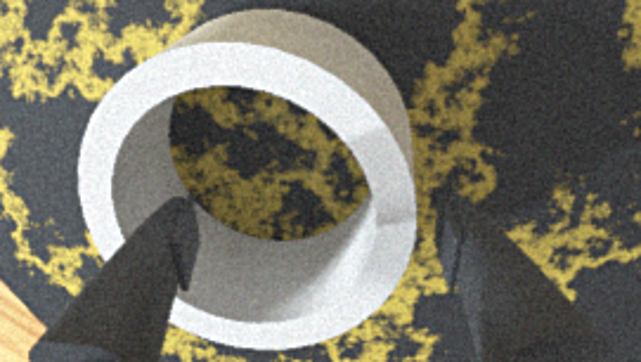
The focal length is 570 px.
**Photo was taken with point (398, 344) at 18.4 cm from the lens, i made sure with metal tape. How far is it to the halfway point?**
9.2 cm

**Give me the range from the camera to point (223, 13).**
approx. 14.2 cm

